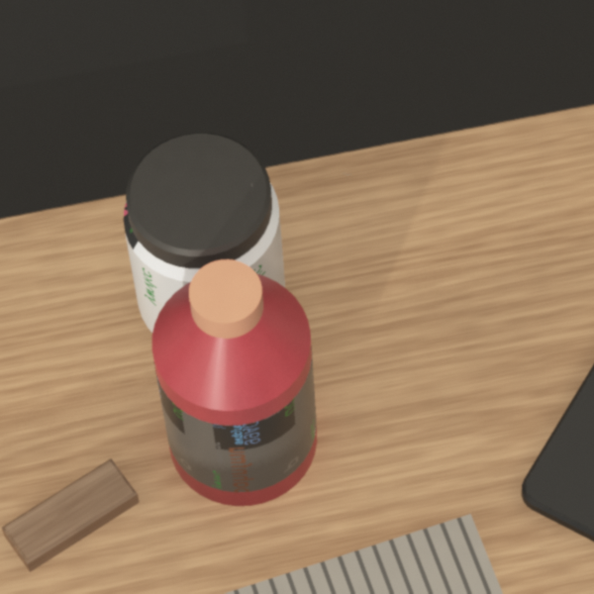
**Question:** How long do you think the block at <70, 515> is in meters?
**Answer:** 0.058m

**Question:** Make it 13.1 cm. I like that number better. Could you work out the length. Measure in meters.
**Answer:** 0.058m

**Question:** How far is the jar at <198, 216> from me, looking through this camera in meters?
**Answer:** 1.125m

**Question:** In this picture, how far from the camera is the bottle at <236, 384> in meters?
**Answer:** 1.073m

